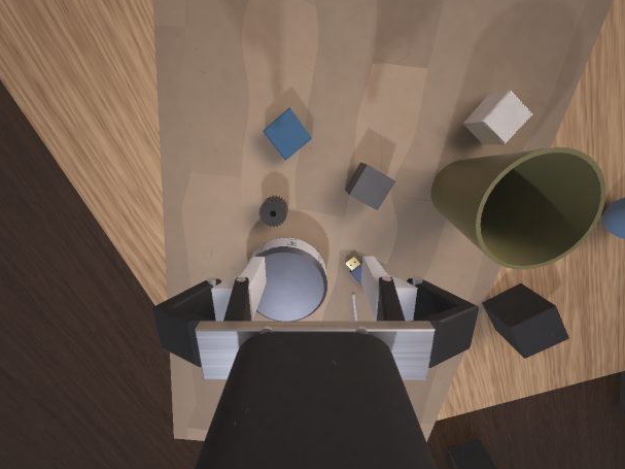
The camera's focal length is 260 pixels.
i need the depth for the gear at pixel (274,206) Roughly 0.243 m.
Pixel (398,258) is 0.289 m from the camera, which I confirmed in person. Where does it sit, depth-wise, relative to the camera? 0.289 m.
